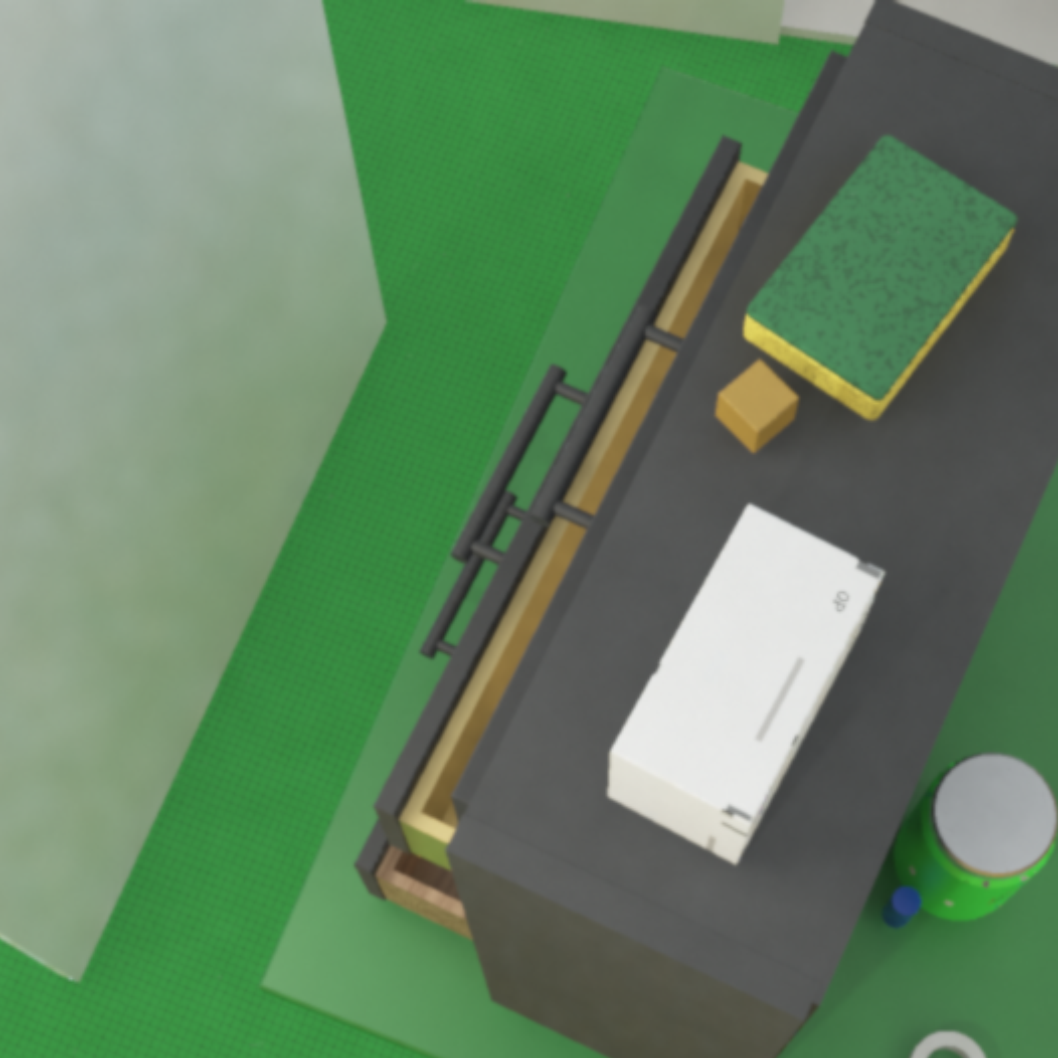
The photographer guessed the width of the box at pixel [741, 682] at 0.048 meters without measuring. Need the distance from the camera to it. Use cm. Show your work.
Physical size ≈ 6.4 cm
Endpoints: (670, 644), (812, 719)
Size in pixels = √((812 − 670)² + (719 − 644)²) = 161 px
Focal length ≈ 2080 px
Distance = focal length × physical size / size in pixels = 2080 × 6.4 / 161 = 82.7 cm
